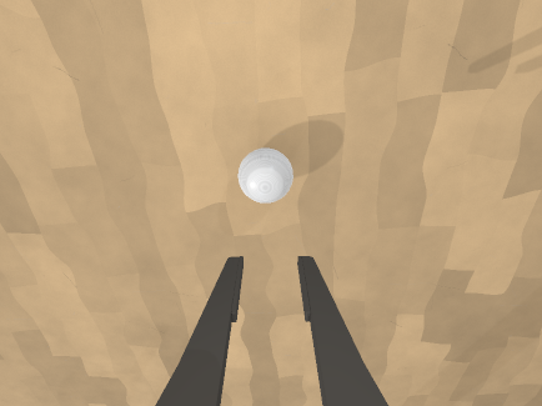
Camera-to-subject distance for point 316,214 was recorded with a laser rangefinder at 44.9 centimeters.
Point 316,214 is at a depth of 44.9 centimeters.
